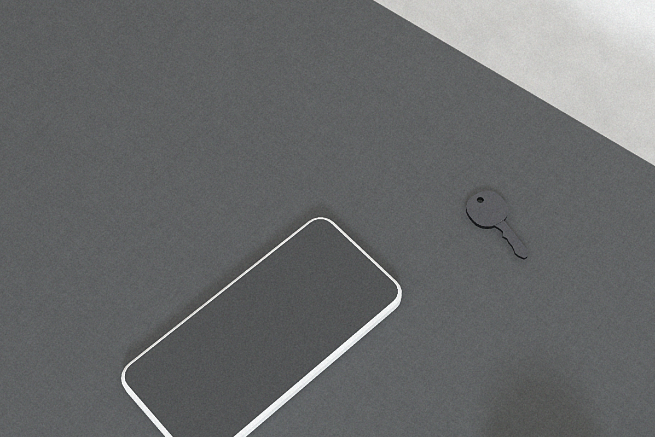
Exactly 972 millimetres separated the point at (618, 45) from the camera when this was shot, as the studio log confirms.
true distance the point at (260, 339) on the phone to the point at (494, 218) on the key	165 millimetres
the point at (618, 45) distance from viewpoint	972 millimetres
